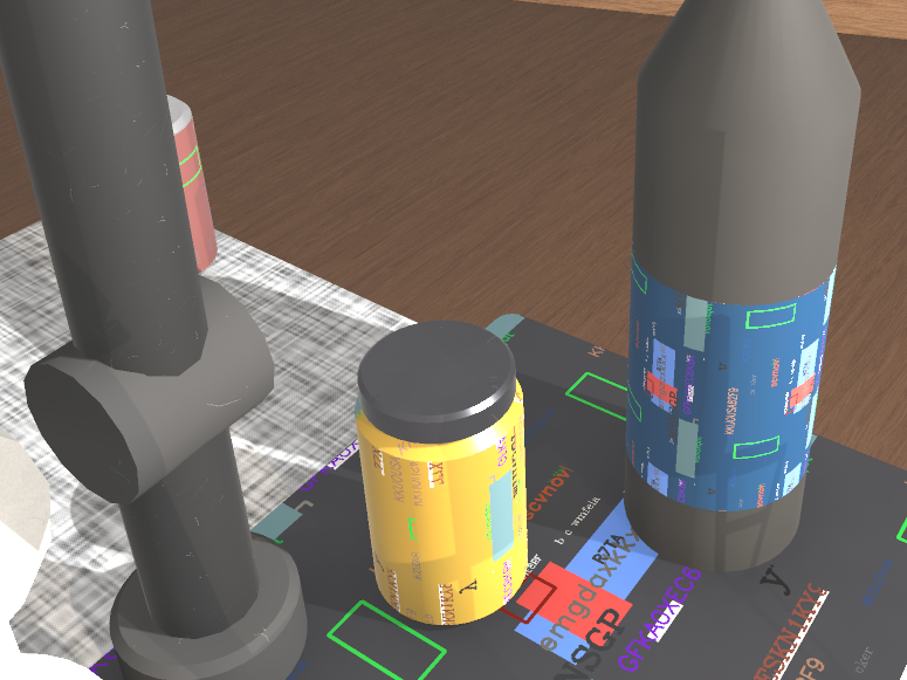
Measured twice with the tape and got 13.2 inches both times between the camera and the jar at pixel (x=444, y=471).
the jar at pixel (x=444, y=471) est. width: 2 inches
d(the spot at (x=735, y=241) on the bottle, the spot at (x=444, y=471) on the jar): 4.3 inches
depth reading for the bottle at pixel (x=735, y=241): 12.8 inches
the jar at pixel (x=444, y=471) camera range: 13.2 inches
